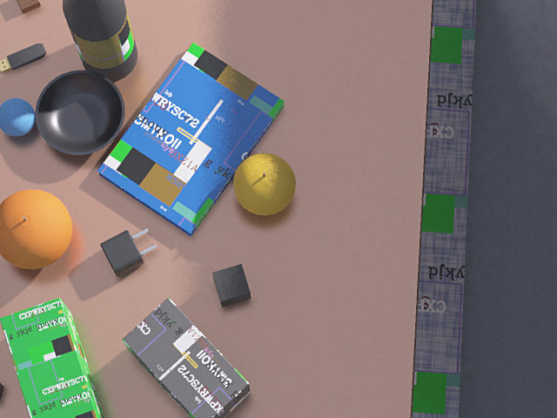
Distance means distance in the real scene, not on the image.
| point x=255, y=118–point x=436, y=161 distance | 0.69 m |
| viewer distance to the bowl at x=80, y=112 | 1.51 m |
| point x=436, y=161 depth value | 2.13 m |
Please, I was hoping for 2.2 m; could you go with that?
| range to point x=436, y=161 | 2.13 m |
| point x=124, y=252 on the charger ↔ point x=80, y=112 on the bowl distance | 0.17 m |
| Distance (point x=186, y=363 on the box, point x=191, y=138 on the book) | 0.25 m |
